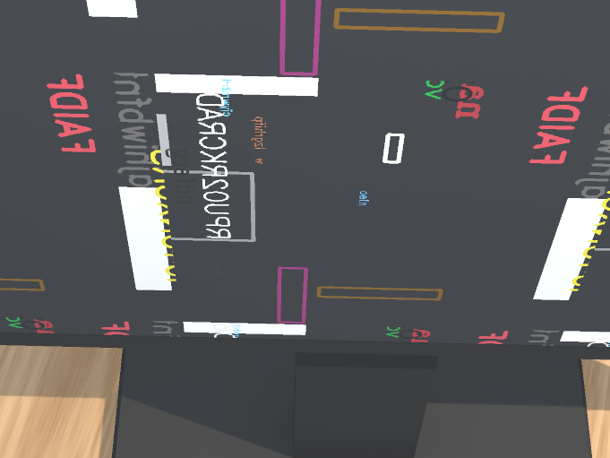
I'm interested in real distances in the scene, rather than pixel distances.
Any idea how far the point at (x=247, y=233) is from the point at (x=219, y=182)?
They're about 2.9 cm apart.
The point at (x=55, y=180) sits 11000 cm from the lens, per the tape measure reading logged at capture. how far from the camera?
I think there's been a mix-up: it looks like 38.9 cm, not 11000 cm.
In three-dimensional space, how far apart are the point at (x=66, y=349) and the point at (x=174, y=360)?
About 5.5 cm.
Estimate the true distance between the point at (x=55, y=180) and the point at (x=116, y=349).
roughly 24.9 cm
